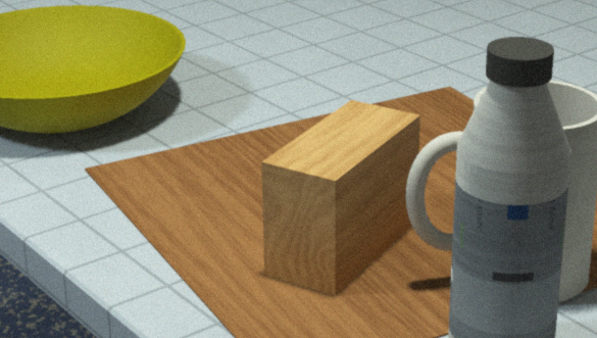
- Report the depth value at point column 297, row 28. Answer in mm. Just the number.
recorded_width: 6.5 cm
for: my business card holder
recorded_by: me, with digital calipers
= 1105
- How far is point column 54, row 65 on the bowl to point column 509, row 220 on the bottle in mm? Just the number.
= 497
